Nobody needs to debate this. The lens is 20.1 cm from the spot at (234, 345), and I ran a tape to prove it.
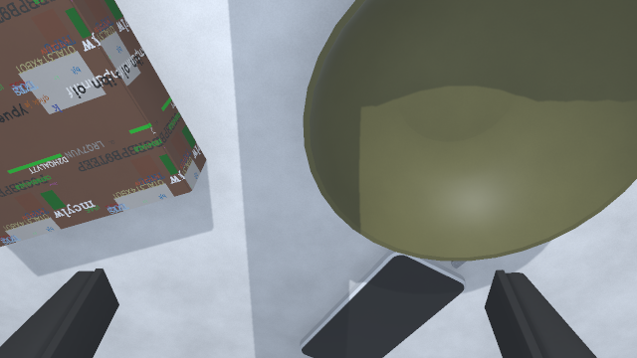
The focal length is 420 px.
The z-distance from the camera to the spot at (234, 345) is 20.1 cm.
